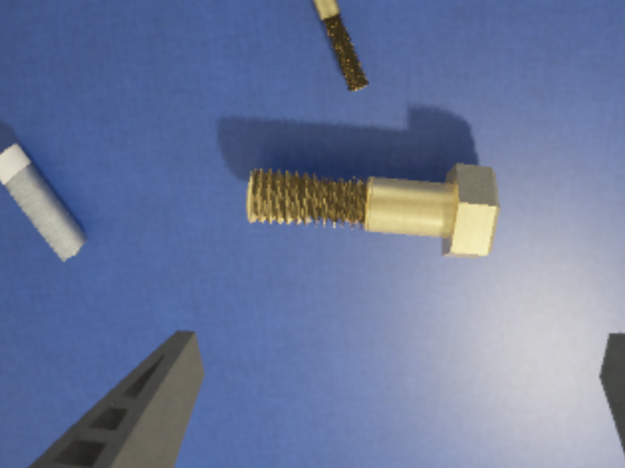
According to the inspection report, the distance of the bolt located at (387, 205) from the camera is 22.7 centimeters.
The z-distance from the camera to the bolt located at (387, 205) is 22.7 centimeters.
